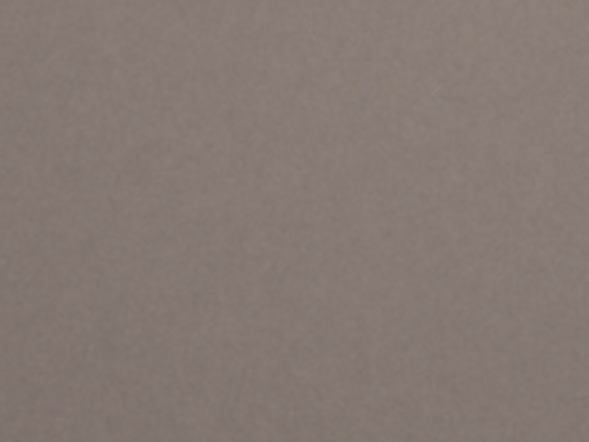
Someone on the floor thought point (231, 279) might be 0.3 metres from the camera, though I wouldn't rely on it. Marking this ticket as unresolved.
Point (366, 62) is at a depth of 0.329 metres.
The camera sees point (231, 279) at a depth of 0.351 metres.
